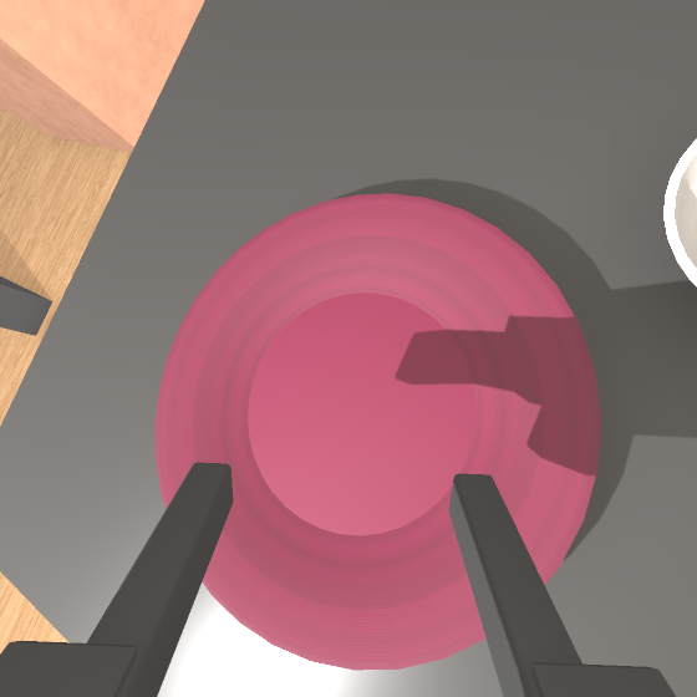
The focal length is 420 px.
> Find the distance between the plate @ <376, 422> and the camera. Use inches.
7.2
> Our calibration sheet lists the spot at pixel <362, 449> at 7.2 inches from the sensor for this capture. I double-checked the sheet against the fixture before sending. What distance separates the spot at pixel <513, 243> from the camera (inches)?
6.4
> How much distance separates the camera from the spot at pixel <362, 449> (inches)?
7.2
